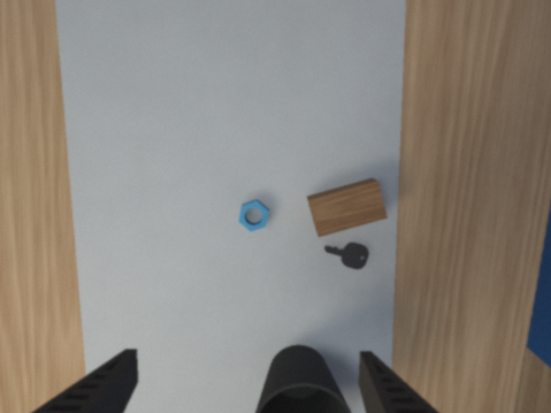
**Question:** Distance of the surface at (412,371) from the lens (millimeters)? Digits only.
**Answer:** 487

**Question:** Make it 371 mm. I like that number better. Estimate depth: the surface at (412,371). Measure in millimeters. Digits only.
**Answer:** 487

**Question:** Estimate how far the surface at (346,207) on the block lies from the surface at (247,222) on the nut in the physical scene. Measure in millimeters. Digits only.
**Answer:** 92

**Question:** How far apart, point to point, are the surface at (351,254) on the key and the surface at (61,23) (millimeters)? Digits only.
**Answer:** 335

